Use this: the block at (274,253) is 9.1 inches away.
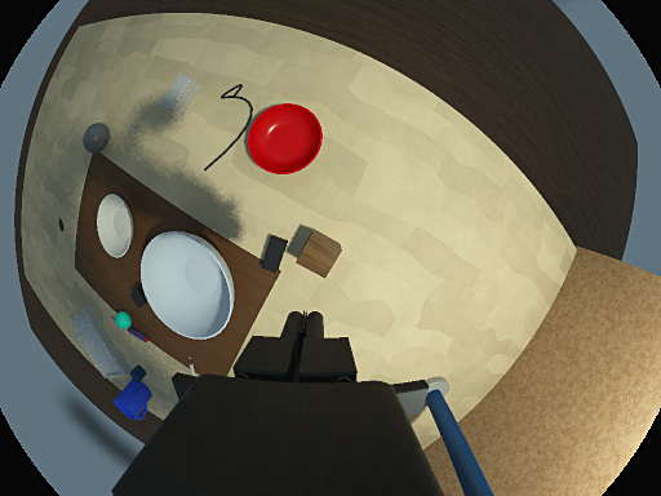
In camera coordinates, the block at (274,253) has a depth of 9.1 inches.
